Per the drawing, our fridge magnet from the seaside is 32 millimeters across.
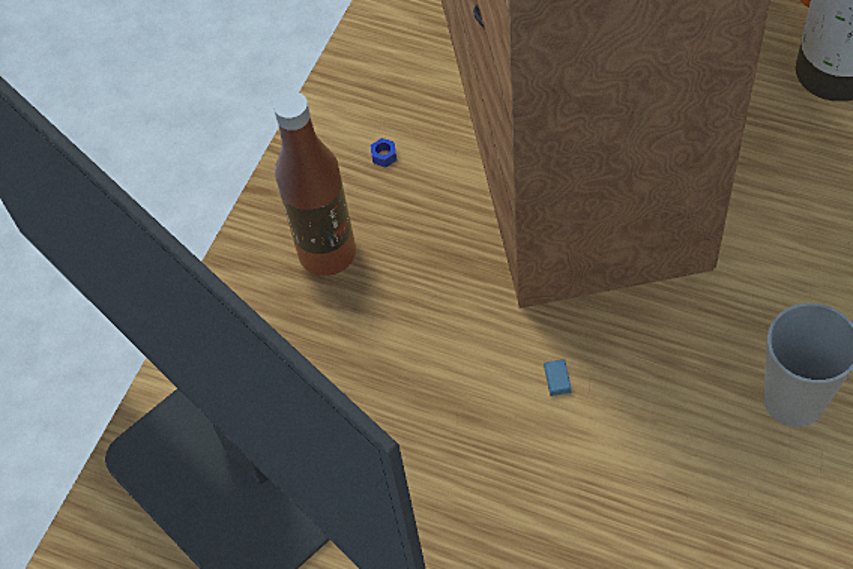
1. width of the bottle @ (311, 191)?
around 57 millimeters
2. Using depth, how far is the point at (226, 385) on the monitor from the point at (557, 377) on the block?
around 400 millimeters
